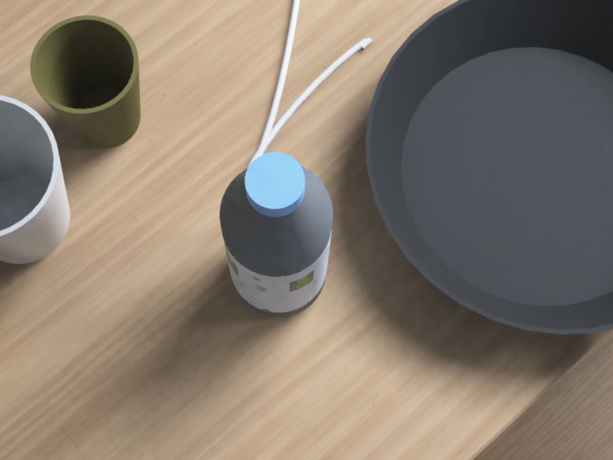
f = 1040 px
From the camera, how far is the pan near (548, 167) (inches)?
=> The pan near (548, 167) is at a depth of 27.8 inches.
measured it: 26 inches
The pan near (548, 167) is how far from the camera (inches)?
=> The scene depth at the pan near (548, 167) is 26 inches.
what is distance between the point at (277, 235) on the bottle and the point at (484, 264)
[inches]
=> The vector from the point at (277, 235) on the bottle to the point at (484, 264) has a length of 7.2 inches.
